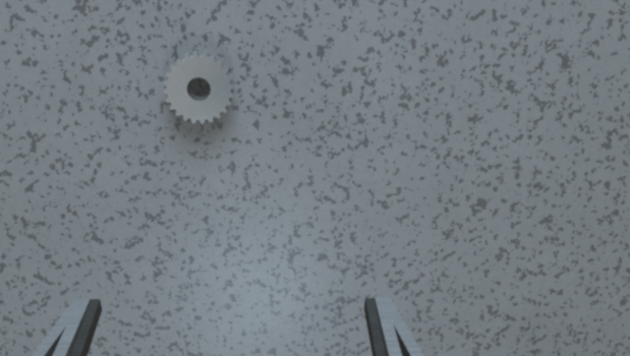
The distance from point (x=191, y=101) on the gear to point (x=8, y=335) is 0.22 m.
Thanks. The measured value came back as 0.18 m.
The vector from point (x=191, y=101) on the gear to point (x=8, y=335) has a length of 0.18 m.
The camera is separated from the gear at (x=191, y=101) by 0.3 m.
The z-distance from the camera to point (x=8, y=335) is 0.34 m.
